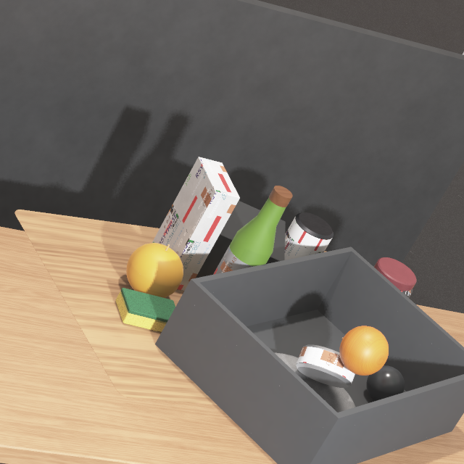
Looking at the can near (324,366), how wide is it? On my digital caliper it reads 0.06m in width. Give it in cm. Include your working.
Actual size = 6.0 cm (as stated)
So the width is 6.0 cm.
